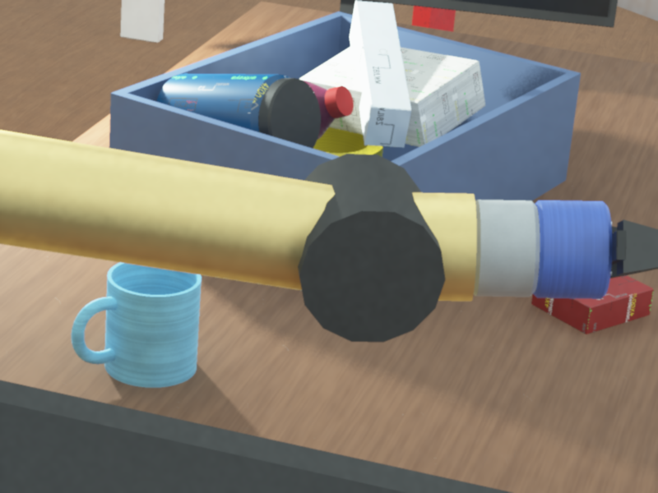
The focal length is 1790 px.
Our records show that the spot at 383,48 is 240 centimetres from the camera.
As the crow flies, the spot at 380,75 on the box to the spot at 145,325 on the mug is 65 centimetres.
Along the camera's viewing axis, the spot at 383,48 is 240 centimetres out.
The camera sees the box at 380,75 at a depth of 235 centimetres.
